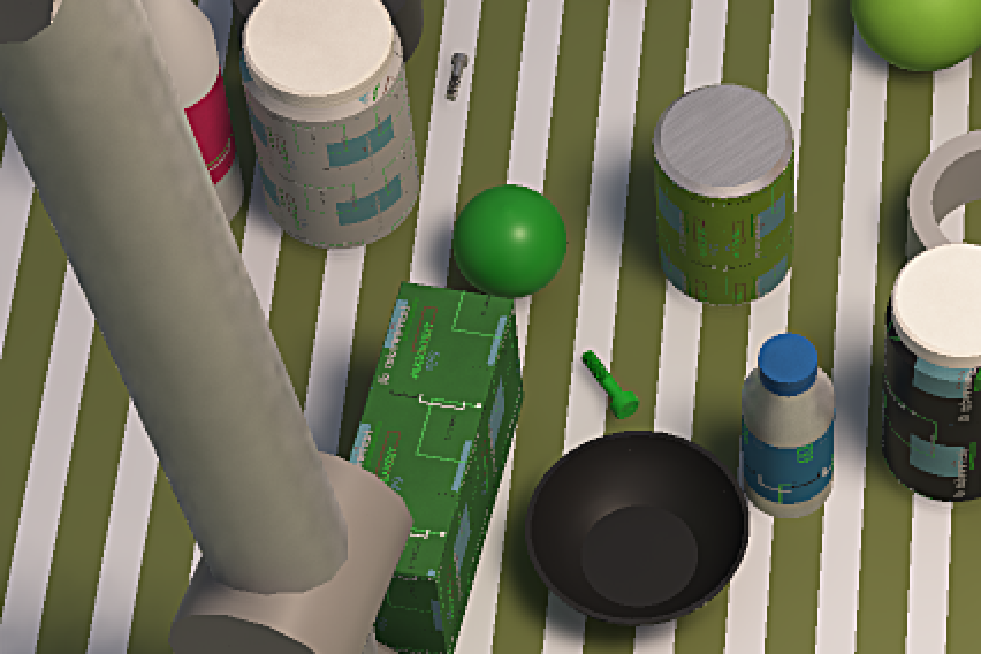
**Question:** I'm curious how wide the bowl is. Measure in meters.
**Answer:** The physical width of the bowl comes out to 0.12 meters.

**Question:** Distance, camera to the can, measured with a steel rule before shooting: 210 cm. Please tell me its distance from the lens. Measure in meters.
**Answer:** The depth of the can is 2.1 meters.

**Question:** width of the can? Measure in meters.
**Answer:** The physical width of the can comes out to 0.07 meters.

